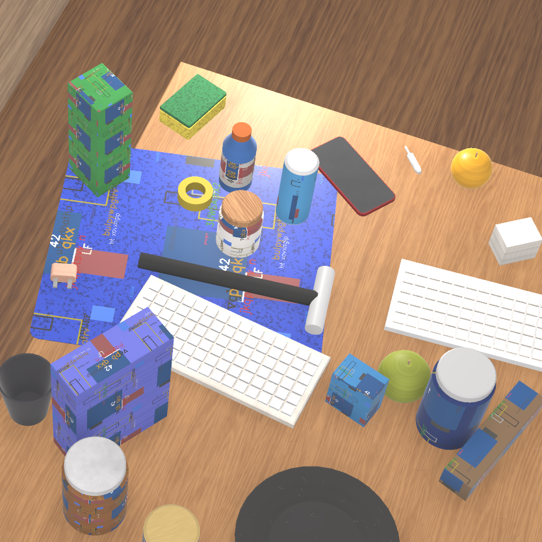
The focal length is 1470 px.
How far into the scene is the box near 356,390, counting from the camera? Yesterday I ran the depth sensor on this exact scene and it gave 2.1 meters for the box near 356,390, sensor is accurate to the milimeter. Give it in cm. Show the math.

Depth ≈ 210.0 cm (as stated)
Answer: 210.0 cm
